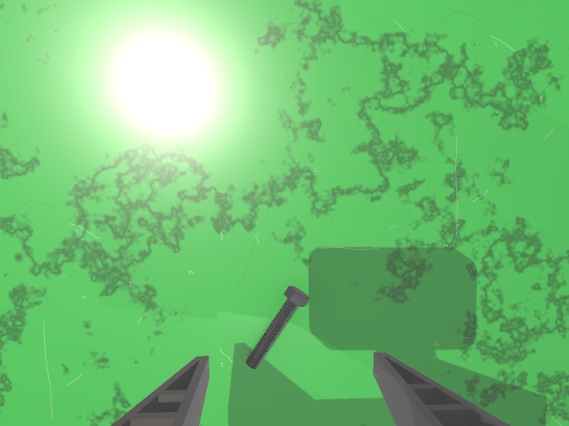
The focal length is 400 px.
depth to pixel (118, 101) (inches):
6.7
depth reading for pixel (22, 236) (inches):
6.8
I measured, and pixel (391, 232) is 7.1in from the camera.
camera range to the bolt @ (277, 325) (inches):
6.8
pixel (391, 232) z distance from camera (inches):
7.1
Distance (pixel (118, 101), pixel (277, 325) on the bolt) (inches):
4.6
